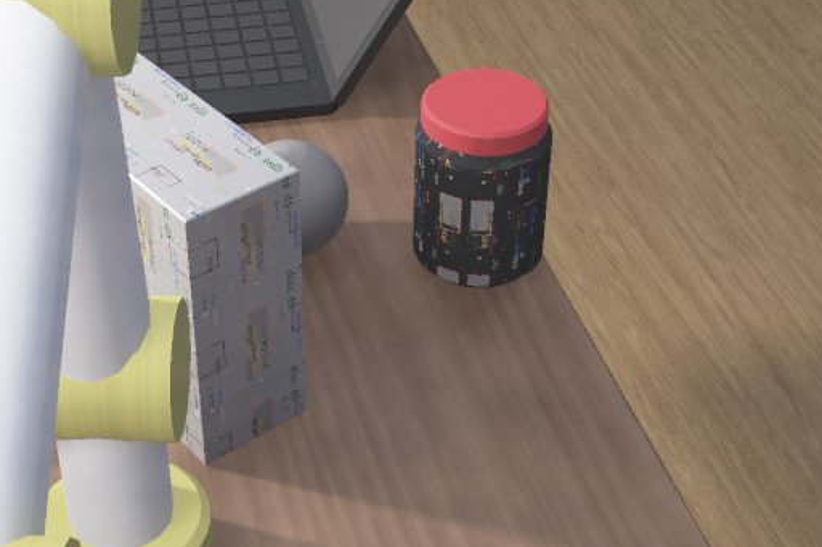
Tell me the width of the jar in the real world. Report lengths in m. Somewhere near 0.071 meters.
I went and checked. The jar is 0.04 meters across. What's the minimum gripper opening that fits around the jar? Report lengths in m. 0.04 meters
